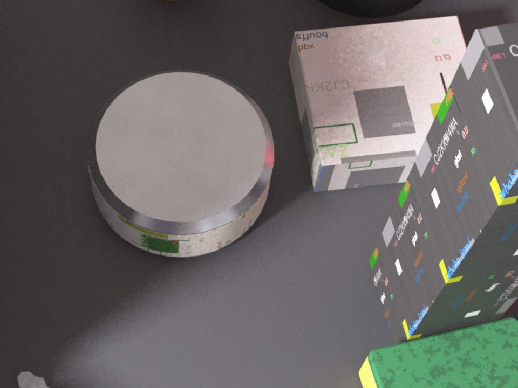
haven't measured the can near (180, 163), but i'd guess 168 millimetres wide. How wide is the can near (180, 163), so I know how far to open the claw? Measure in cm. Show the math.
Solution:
Distance from the camera ≈ 45.9 cm
Edges: (88, 163), (273, 163)
Size in pixels = 273 - 88 = 185 px
Focal length ≈ 1020 px
Actual size = distance from the camera * size in pixels / focal length = 45.9 * 185 / 1020 = 8.3 cm
